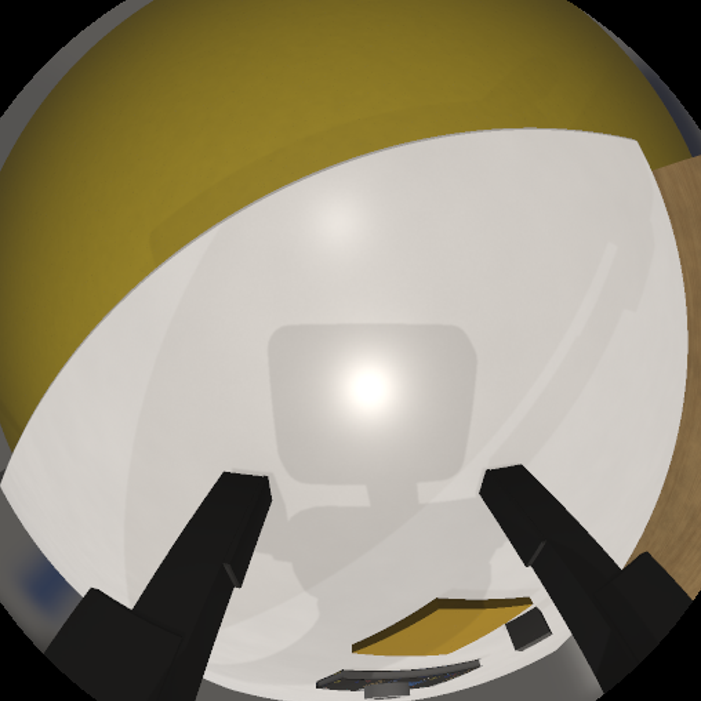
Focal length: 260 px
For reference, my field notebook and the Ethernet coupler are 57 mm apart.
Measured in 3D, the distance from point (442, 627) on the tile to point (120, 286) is 1245 mm.
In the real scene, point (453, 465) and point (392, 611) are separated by 102 mm, point to point.
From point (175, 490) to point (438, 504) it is 96 mm.
